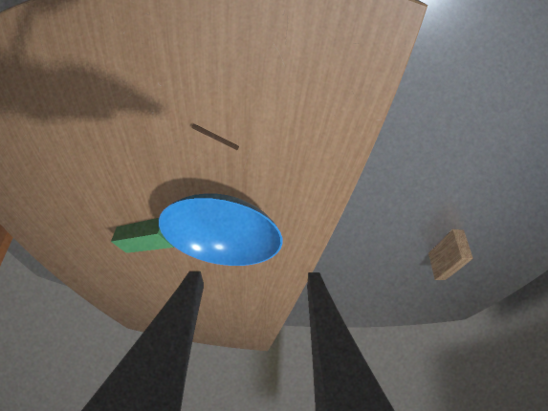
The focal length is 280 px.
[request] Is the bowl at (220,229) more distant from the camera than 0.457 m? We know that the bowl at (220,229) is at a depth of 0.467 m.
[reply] Yes
